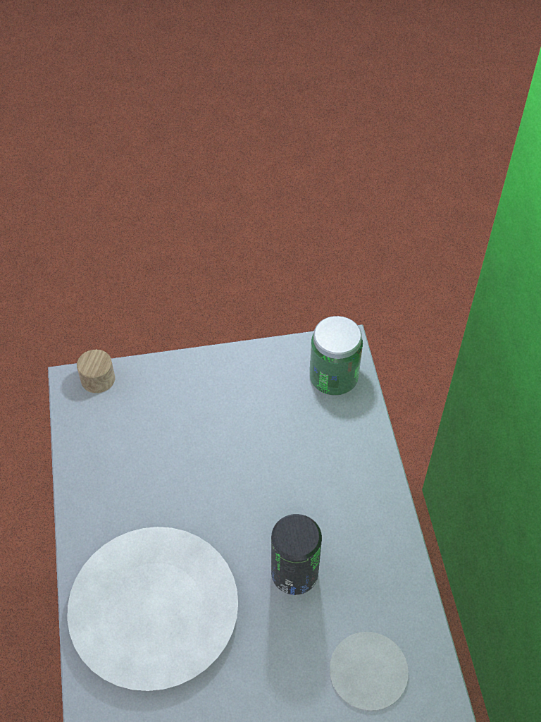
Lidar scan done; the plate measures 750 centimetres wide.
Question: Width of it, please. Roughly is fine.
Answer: 750 centimetres can't be right. It looks like about 23 centimetres.

